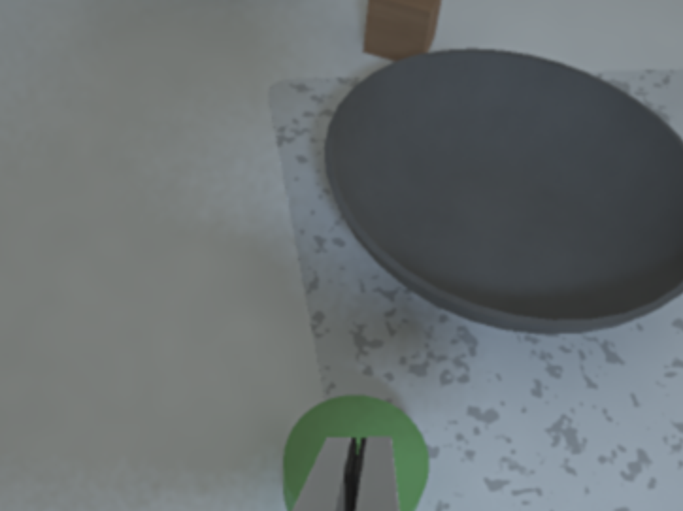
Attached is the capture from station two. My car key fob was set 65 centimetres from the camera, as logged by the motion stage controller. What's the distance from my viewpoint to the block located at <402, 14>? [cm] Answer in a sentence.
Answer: Along the camera's viewing axis, the block located at <402, 14> is 36 centimetres out.
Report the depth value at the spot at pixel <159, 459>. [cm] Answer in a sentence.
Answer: The z-distance from the camera to the spot at pixel <159, 459> is 22.7 centimetres.
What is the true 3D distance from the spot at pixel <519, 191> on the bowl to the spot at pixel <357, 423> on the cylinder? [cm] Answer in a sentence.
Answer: A string stretched from the spot at pixel <519, 191> on the bowl to the spot at pixel <357, 423> on the cylinder would measure 15 centimetres.
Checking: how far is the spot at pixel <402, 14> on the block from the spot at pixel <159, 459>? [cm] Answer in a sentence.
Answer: In the real scene, the spot at pixel <402, 14> on the block and the spot at pixel <159, 459> are separated by 24.7 centimetres, point to point.
